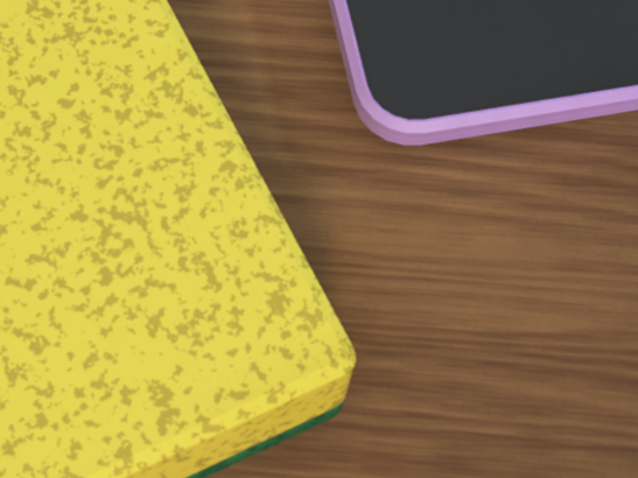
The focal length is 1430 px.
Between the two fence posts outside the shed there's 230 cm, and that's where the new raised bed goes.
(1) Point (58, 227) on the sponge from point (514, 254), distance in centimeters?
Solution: about 8 cm
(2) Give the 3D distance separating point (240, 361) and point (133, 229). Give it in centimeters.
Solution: about 3 cm
